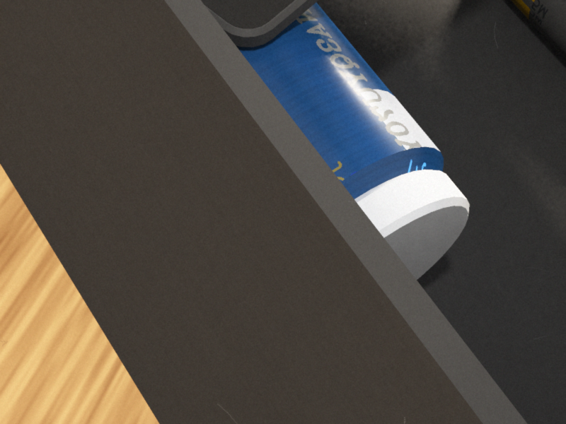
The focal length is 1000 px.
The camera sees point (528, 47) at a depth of 514 millimetres.
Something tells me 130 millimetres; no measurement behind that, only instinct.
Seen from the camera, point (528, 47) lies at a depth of 514 millimetres.
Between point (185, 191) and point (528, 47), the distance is 305 millimetres.
